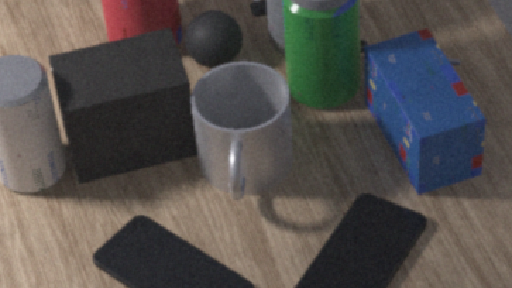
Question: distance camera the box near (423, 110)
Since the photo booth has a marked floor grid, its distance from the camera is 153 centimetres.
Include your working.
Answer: Distance ≈ 153.0 cm (given)
No estimate is needed, so the answer is 153.0 cm.
